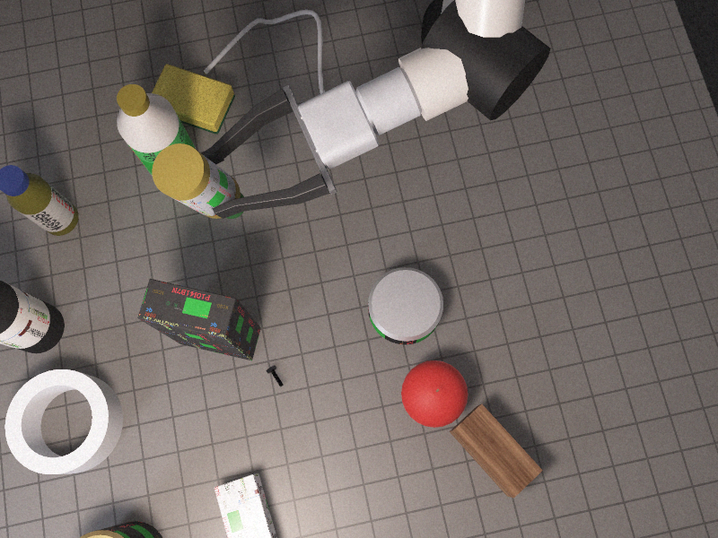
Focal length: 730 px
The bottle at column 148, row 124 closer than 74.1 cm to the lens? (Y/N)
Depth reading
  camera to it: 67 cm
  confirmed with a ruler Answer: Y
